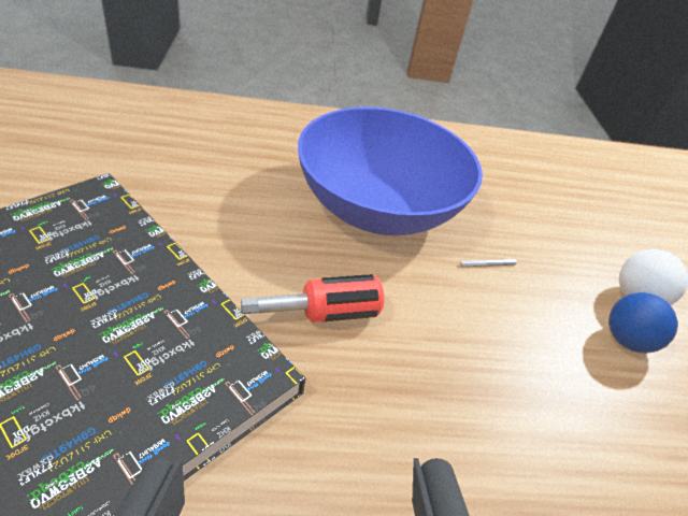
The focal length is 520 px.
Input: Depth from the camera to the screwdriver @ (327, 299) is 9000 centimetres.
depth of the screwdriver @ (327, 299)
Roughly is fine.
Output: Roughly 31 centimetres. The 9000 centimetres figure must have the wrong number or unit.
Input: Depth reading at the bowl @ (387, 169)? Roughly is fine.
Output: 45 centimetres
